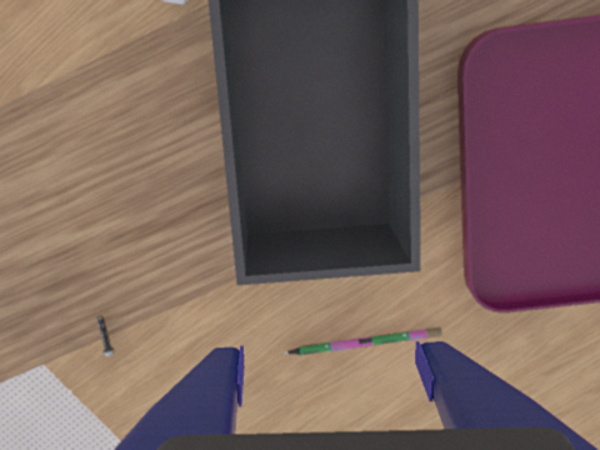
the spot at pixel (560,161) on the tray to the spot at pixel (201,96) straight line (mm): 280
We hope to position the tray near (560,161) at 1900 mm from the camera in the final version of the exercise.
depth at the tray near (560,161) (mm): 552
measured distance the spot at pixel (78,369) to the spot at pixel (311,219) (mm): 239
